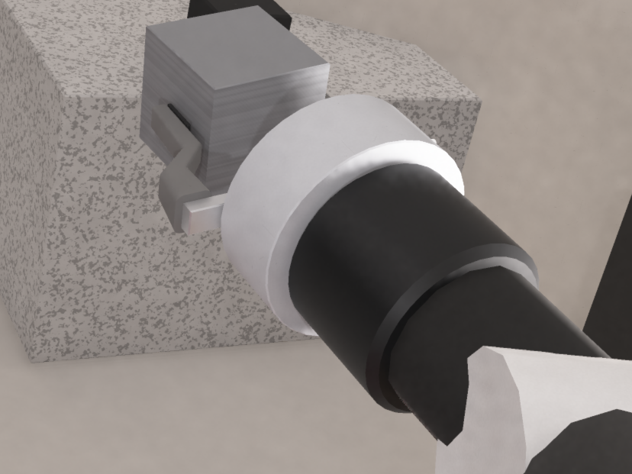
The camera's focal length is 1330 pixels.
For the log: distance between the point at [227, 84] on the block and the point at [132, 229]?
1971 millimetres

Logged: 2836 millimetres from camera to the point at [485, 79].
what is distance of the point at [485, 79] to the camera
2836 millimetres

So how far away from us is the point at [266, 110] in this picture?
501 millimetres

